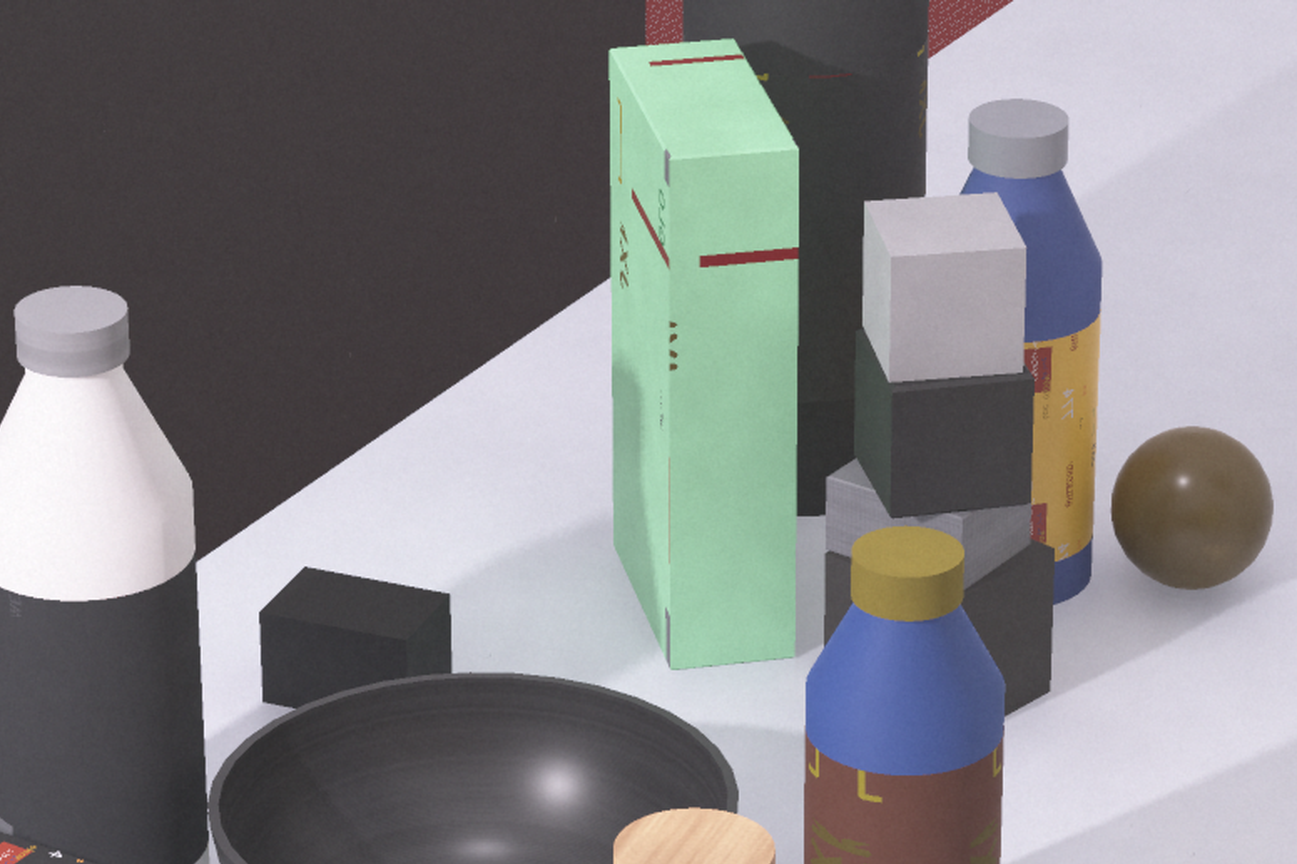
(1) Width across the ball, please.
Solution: 5 cm
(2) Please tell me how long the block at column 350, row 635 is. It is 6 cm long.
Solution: 6 cm
